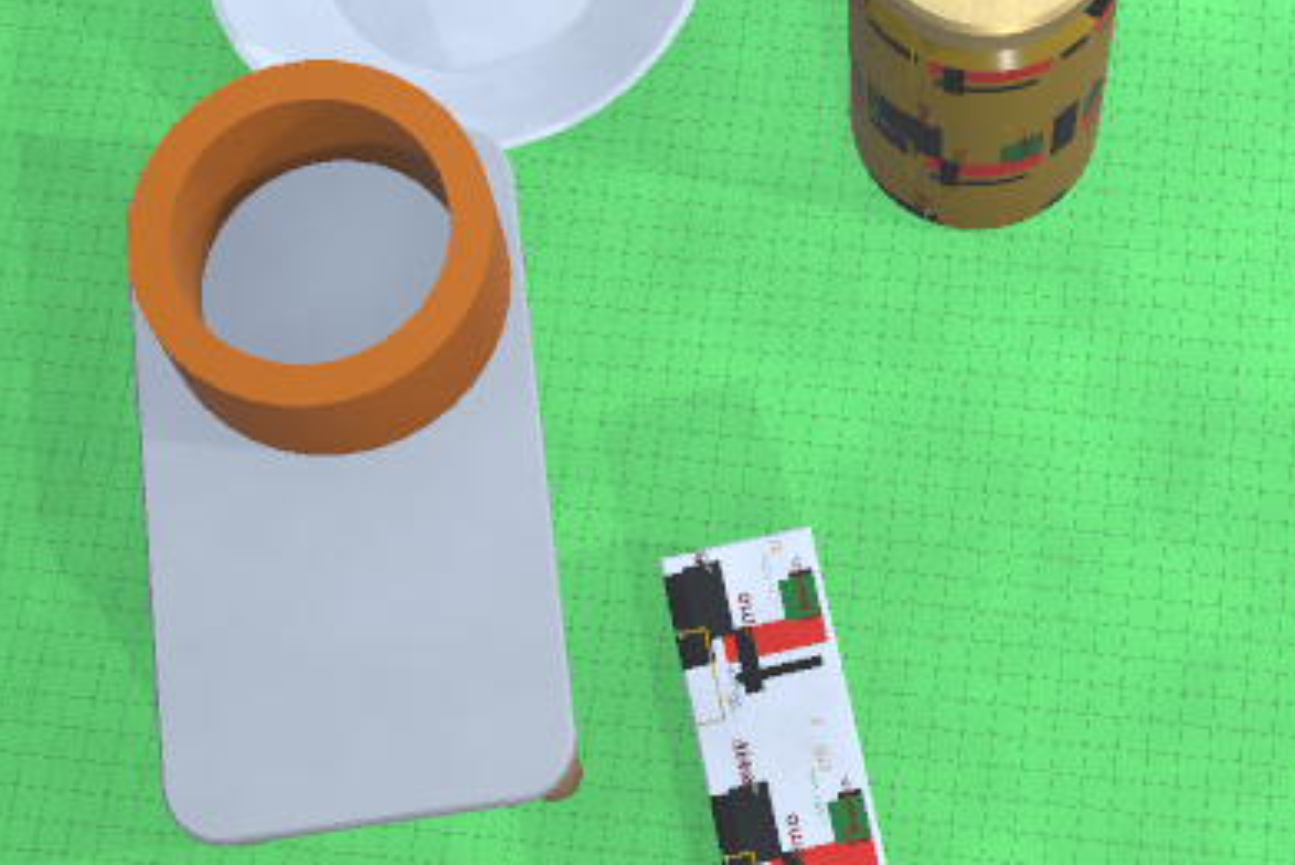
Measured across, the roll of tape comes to 97 millimeters.
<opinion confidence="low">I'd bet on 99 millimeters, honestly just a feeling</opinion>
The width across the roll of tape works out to 97 millimeters.
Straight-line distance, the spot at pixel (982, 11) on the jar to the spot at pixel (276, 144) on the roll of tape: 207 millimeters.
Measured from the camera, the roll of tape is 970 millimeters away.
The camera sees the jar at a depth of 915 millimeters.
